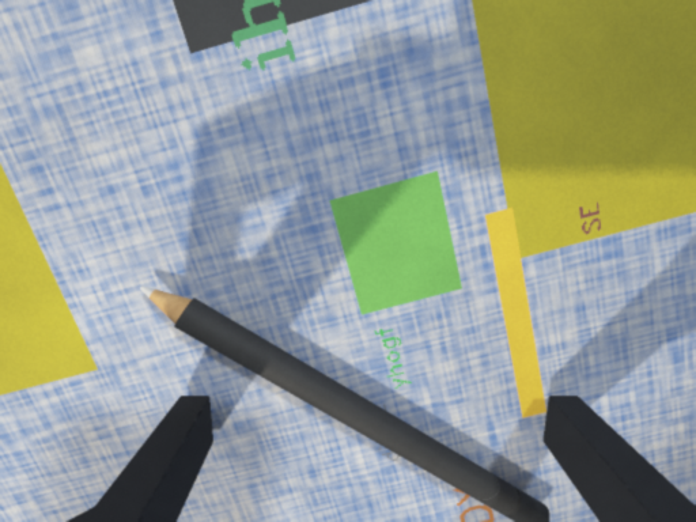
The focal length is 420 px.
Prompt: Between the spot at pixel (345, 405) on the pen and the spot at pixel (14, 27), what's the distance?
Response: ~11.7 centimetres.

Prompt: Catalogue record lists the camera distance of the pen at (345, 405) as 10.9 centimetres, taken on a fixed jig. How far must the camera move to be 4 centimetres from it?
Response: 6.9 centimetres.

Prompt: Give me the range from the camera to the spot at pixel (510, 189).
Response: ~10.4 centimetres.

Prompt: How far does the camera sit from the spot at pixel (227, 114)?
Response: ~9.8 centimetres.

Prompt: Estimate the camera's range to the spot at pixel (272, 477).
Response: ~12.4 centimetres.

